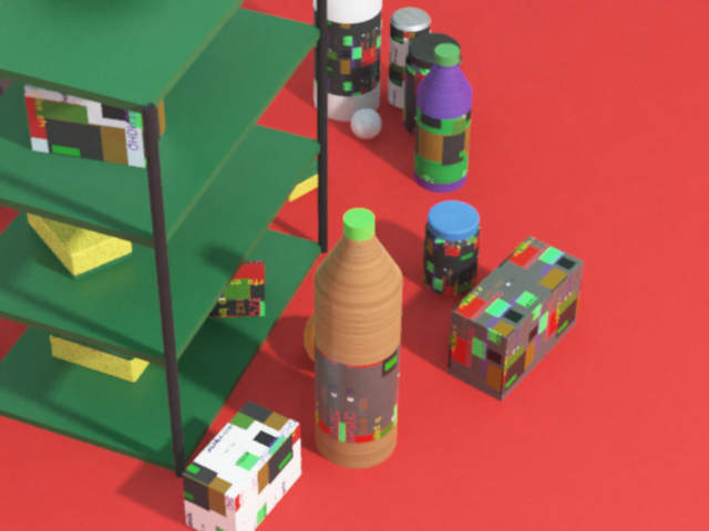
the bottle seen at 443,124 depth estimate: 208 centimeters
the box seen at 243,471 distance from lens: 170 centimeters
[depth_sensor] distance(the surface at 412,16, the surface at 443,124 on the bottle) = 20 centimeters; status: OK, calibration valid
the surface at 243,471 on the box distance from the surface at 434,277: 40 centimeters
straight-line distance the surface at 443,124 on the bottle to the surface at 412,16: 20 centimeters
